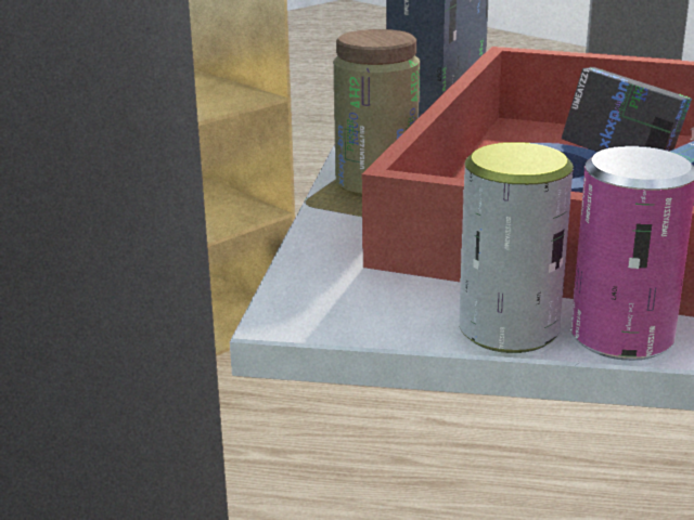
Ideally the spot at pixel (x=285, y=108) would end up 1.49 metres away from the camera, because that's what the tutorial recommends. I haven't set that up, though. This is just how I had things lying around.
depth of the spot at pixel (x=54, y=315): 0.907 metres
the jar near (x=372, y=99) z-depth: 0.871 metres
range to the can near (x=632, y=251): 0.626 metres
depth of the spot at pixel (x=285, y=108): 1.929 metres
